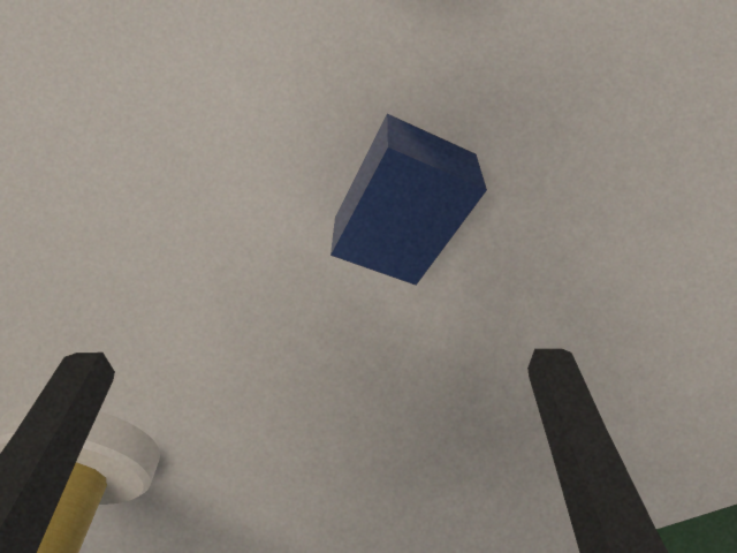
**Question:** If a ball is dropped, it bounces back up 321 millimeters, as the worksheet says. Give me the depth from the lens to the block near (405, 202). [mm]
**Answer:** ~135 millimeters

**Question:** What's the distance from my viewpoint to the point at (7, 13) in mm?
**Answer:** ~122 millimeters

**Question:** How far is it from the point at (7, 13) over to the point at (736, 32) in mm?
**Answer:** ~190 millimeters

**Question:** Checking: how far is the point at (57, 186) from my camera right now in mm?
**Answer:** ~158 millimeters

